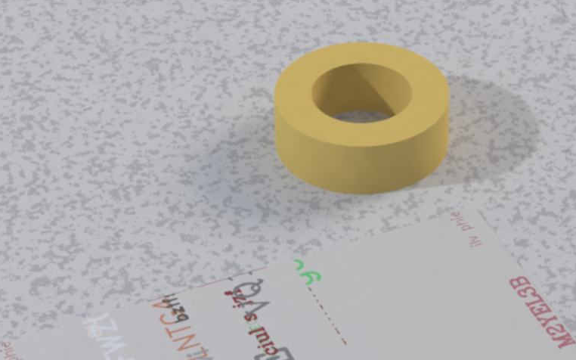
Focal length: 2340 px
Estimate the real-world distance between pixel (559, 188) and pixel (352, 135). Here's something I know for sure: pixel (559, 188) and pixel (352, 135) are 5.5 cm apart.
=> 5.5 cm
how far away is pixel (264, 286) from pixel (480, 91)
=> 9.7 cm
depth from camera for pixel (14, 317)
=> 56.3 cm
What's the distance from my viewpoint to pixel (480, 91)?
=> 63 cm
